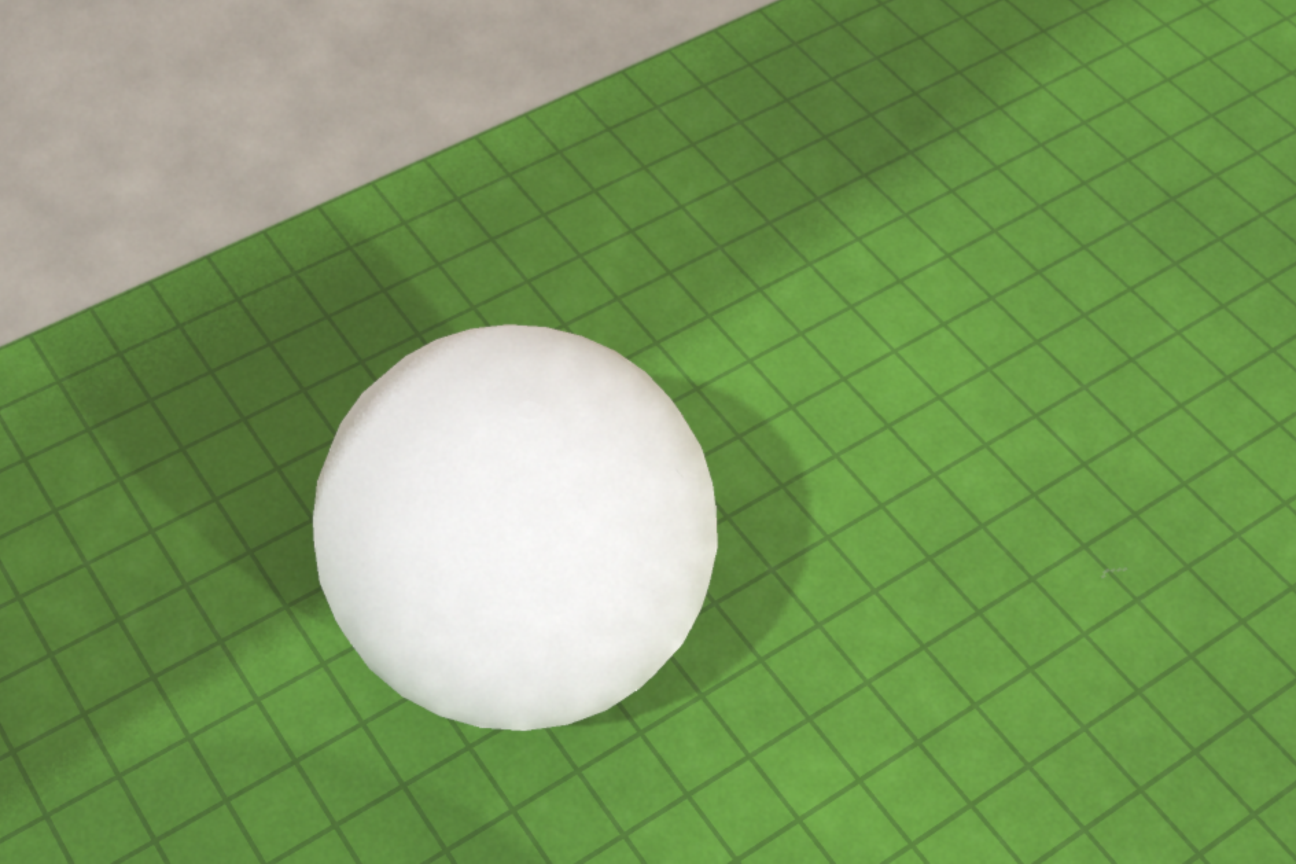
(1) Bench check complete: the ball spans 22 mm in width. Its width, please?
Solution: 22 mm.
